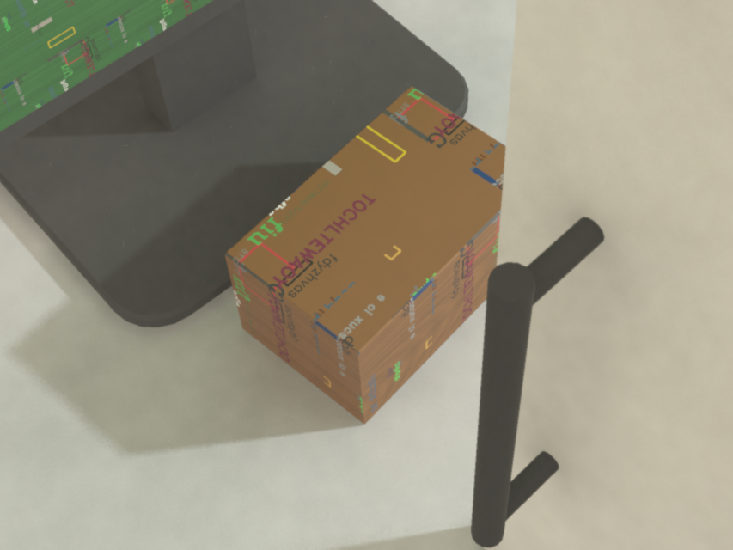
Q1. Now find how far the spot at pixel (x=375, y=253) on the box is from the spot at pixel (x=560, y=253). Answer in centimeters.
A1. 24.6 cm

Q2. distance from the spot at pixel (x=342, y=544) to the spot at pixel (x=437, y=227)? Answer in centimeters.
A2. 14.1 cm

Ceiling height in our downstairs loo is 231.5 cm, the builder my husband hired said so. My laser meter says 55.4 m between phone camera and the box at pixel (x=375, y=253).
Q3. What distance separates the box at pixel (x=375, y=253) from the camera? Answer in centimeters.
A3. 55.4 m can't be right. It looks like about 55.4 cm.

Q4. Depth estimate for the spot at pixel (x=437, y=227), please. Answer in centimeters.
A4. 56 cm

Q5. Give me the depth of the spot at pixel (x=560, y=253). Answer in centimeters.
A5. 31.2 cm

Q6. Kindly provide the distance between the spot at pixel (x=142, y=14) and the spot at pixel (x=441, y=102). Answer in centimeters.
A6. 16.8 cm

